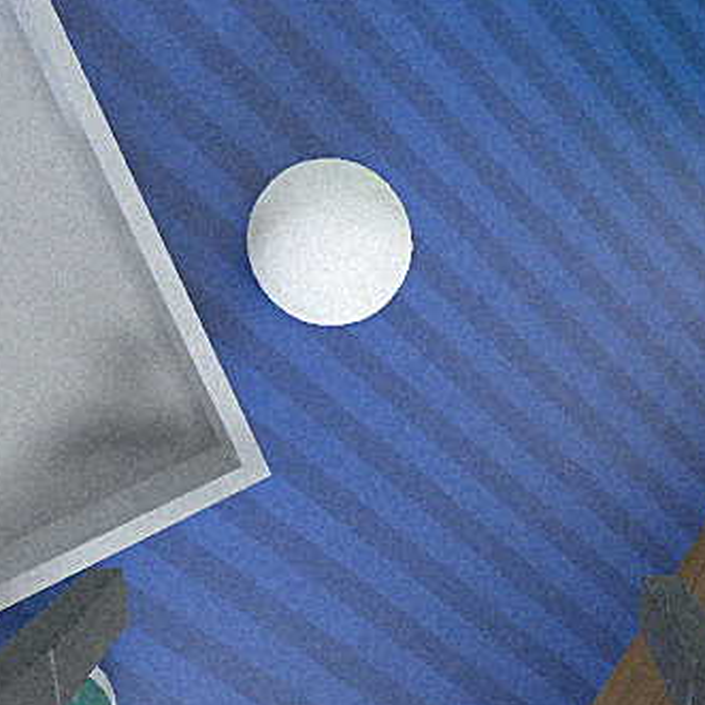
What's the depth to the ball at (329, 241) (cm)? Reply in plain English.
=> About 25.5 cm.
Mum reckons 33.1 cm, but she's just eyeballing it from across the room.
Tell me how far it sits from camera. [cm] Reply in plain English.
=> I'd estimate 25.5 cm.
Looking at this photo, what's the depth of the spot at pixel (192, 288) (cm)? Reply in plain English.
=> Somewhere near 30.5 cm.
